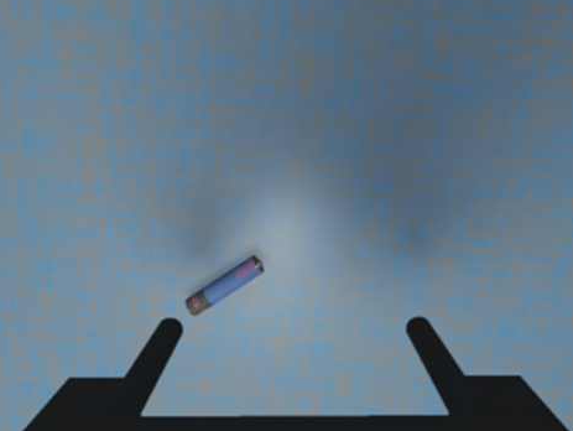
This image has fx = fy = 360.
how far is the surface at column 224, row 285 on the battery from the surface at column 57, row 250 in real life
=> About 8.9 cm
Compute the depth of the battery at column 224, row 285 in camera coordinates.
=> About 18.3 cm
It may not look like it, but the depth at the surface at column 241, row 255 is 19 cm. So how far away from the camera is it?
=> 19 cm
